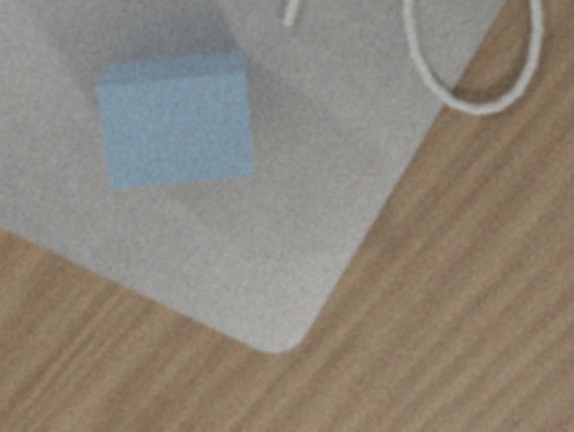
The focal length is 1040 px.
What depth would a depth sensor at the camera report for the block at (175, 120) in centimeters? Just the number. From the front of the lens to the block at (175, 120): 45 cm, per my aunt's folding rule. 45
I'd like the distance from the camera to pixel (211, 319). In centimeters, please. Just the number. 54.8
